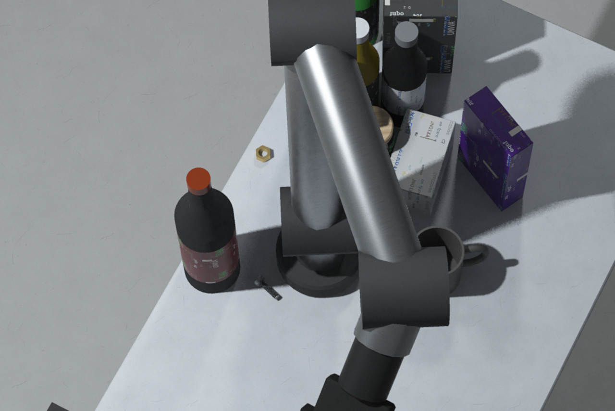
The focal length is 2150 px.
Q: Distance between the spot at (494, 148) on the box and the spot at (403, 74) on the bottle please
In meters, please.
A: ~0.16 m.
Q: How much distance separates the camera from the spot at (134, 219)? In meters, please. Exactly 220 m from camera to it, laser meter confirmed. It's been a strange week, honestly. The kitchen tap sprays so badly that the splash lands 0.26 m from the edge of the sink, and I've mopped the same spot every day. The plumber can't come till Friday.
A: 220 m can't be right. It looks like about 3.83 m.
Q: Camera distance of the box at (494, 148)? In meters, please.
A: ~2.8 m.
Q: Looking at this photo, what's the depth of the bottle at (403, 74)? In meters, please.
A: ~2.84 m.
